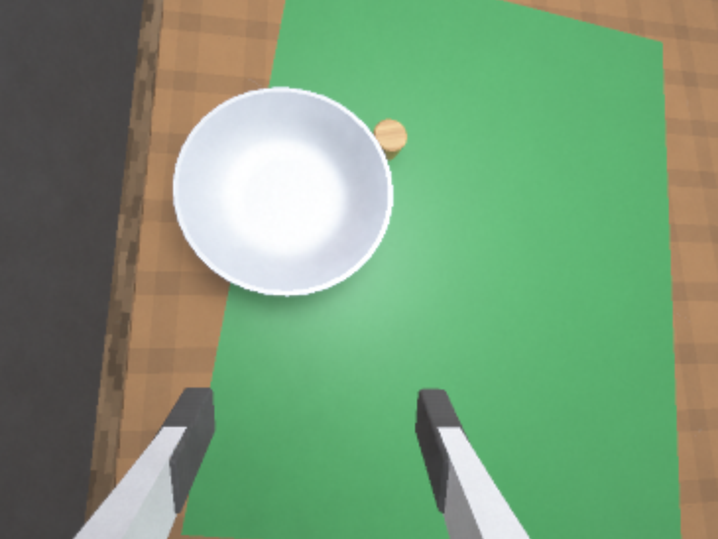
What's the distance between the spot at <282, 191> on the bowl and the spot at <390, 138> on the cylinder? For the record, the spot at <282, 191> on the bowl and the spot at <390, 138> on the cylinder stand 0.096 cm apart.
About 0.096 m, going by the photo. Is 0.096 cm a typo?

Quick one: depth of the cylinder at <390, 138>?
0.303 m.

